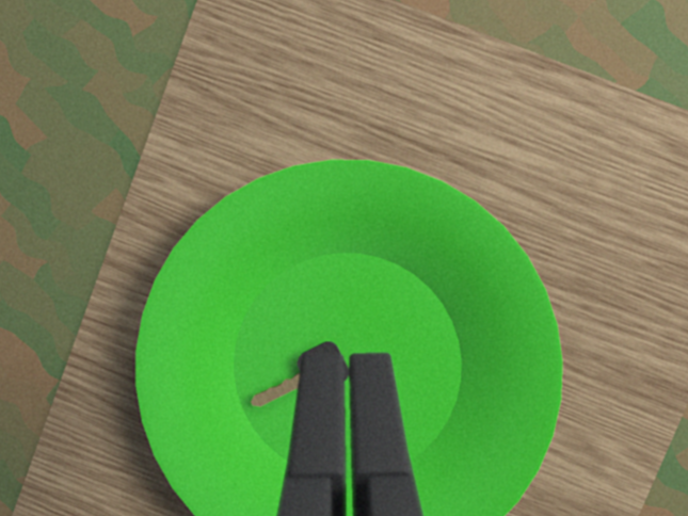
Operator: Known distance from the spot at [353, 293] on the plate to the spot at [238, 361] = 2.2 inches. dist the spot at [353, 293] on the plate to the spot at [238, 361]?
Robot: 2.2 inches.
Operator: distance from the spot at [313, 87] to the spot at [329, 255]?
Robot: 2.7 inches.
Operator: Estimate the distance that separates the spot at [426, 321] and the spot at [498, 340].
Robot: 1.1 inches.
